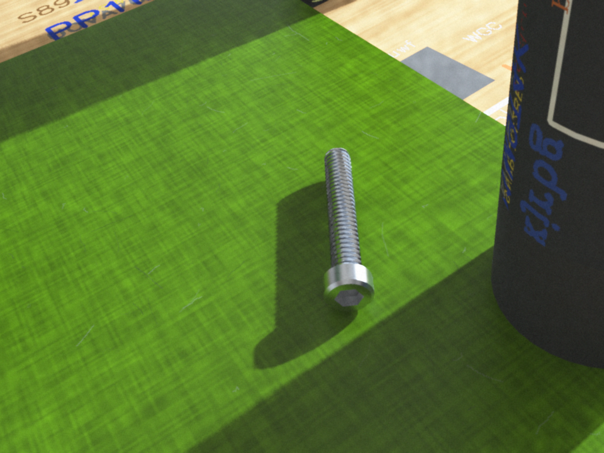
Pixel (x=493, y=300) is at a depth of 19.1 cm.
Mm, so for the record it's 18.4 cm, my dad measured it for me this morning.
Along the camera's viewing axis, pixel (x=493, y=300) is 18.4 cm out.
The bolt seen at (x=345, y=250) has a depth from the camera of 19.1 cm.
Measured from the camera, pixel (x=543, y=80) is 12.1 cm away.
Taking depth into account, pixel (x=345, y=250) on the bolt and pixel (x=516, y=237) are 5.4 cm apart.
